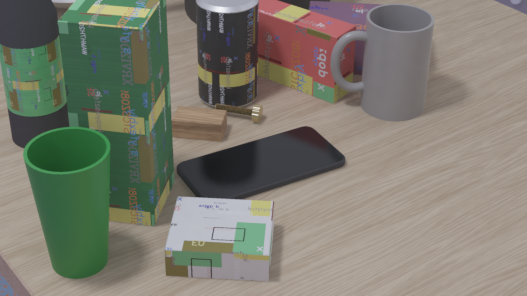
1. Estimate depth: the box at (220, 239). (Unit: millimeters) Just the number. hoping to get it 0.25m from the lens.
768
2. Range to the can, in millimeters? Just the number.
961
